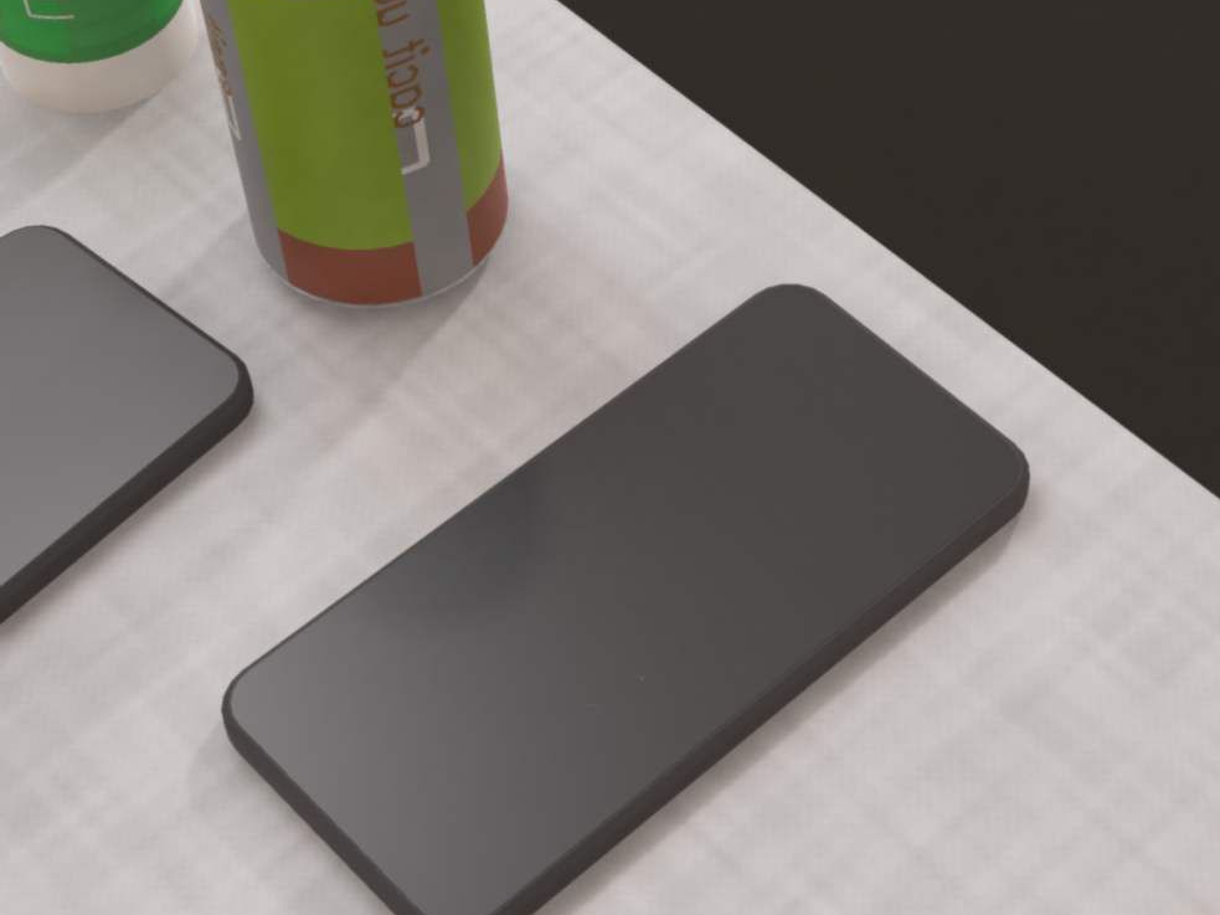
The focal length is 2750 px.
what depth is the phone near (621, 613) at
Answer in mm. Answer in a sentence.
The camera is 505 millimetres from the phone near (621, 613).
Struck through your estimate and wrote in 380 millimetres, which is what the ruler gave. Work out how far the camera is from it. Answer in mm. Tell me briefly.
Depth: 380 millimetres.
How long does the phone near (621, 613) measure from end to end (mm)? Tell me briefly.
111 millimetres end to end.
